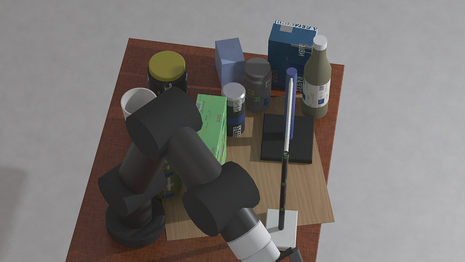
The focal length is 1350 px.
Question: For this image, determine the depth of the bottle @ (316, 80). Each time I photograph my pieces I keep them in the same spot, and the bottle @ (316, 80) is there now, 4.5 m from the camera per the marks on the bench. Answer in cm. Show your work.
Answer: Distance from the camera ≈ 450.0 cm, as given
No estimate is needed, so the answer is 450.0 cm.
